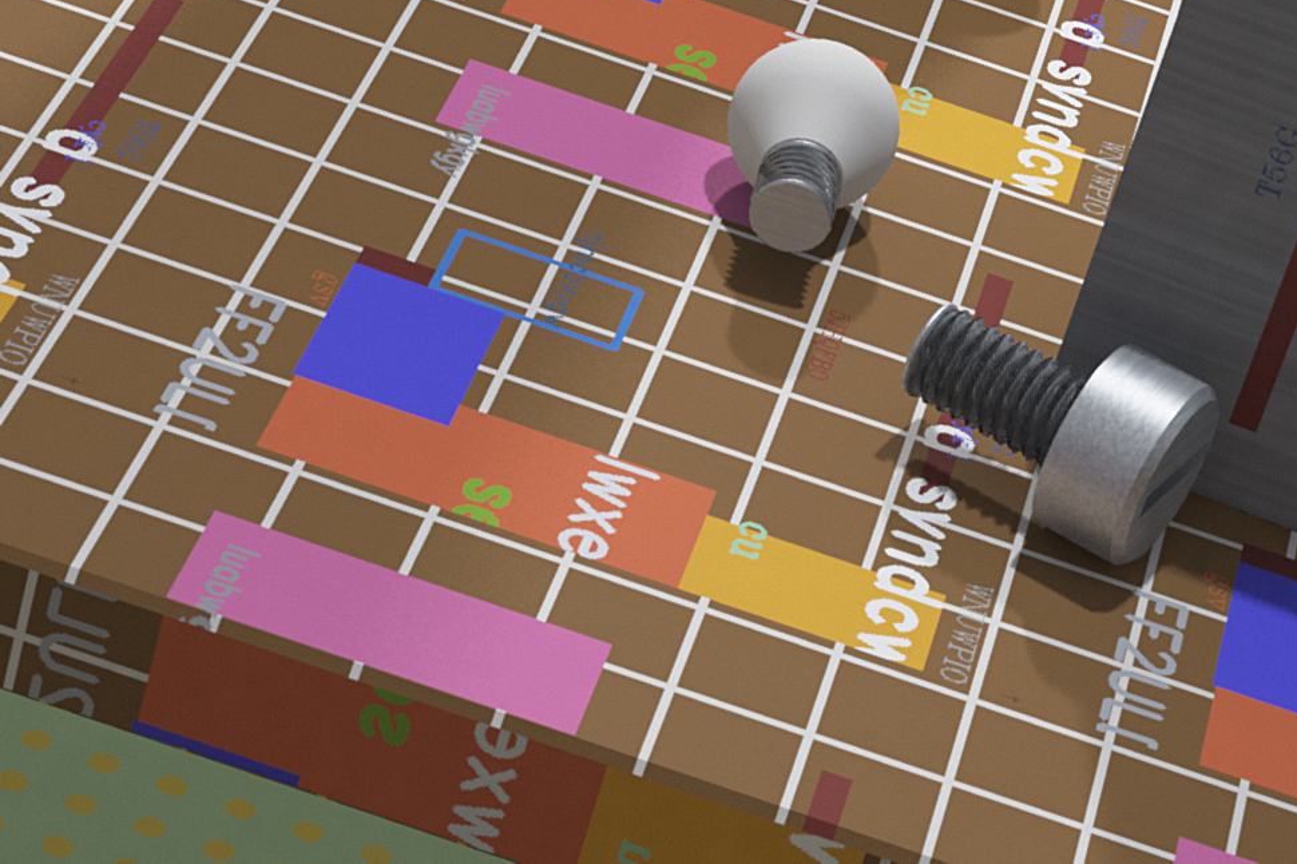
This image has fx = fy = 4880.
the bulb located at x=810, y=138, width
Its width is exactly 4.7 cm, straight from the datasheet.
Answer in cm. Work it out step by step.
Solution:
Real size = 4.7 cm (given)
There's nothing to calculate: the width is 4.7 cm.
